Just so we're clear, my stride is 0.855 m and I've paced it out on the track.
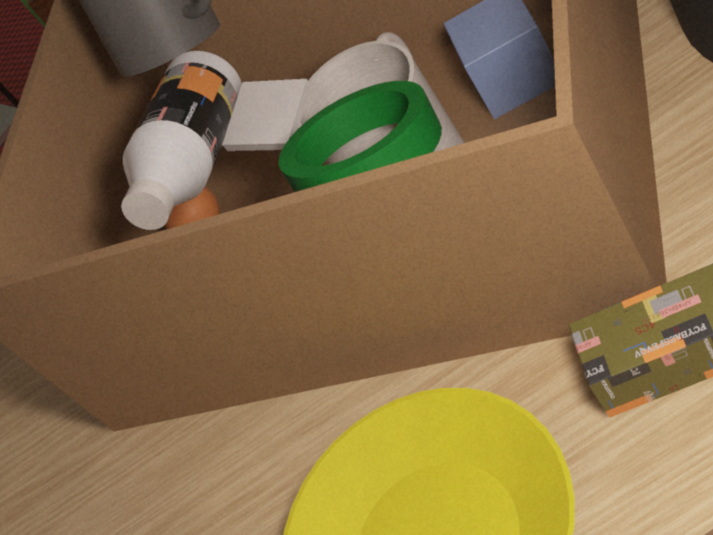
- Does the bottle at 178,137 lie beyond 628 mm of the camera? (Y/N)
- Y
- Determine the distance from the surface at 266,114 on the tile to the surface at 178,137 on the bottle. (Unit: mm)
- 74 mm
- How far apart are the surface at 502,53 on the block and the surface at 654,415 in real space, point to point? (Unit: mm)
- 281 mm
